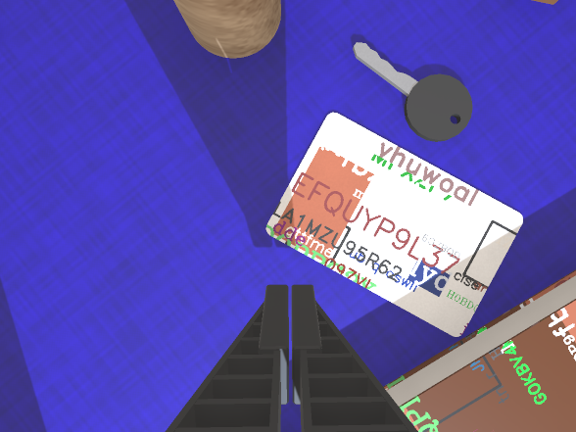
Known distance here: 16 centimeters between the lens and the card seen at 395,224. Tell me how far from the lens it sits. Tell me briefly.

Depth: 16 centimeters.

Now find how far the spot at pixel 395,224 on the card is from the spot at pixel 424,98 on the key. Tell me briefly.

I get 4.9 centimeters.

